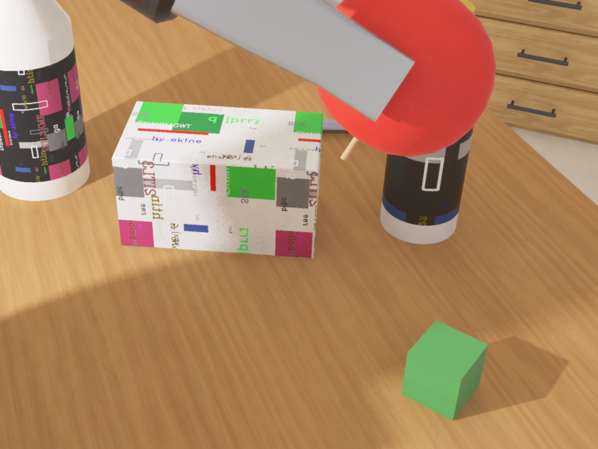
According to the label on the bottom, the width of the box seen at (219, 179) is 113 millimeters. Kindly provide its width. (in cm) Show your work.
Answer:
Real size = 11.3 cm (as stated)
There's nothing to calculate: the width is 11.3 cm.
